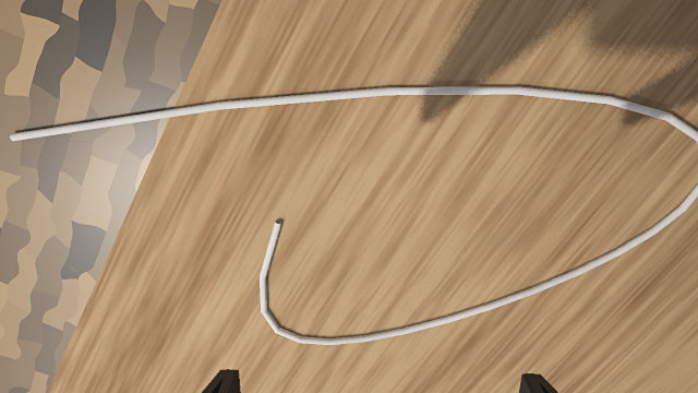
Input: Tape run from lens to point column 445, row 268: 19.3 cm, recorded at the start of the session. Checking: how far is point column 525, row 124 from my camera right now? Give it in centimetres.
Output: 17
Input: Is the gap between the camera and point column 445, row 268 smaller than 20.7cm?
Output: Yes
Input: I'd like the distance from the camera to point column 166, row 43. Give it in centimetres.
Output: 16.1
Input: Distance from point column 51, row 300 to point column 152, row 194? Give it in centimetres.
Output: 6.9
